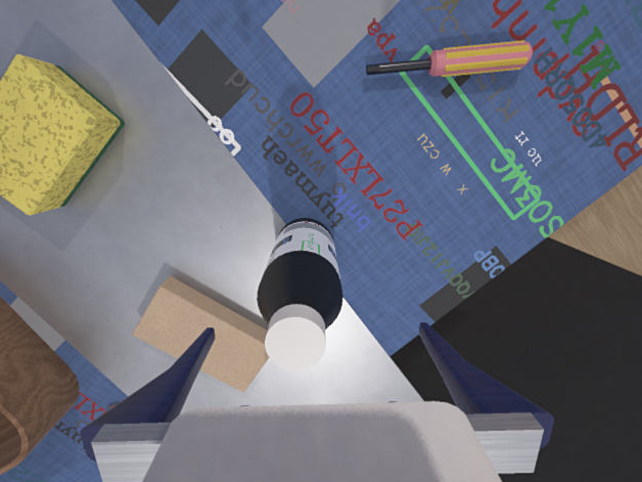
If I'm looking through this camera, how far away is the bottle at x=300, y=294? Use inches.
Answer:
7 inches
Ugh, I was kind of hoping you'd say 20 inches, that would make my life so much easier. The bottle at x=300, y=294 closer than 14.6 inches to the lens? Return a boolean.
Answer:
true
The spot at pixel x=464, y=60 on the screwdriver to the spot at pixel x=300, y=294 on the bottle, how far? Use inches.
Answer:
8.6 inches
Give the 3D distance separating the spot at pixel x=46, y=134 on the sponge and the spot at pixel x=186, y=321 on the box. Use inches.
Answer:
7.2 inches
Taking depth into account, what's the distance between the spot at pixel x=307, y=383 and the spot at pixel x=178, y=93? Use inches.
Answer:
12.1 inches
